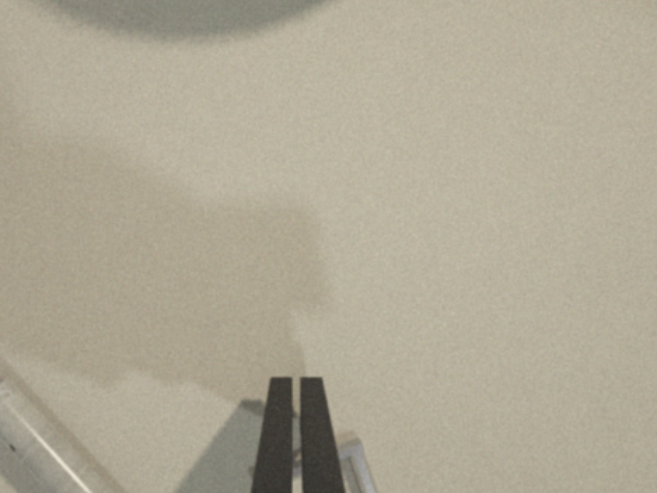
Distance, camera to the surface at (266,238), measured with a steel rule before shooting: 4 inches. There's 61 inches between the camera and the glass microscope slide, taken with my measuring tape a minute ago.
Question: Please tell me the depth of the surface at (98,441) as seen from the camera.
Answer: 4 inches

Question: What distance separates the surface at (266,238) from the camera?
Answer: 4 inches

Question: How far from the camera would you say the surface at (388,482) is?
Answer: 4 inches

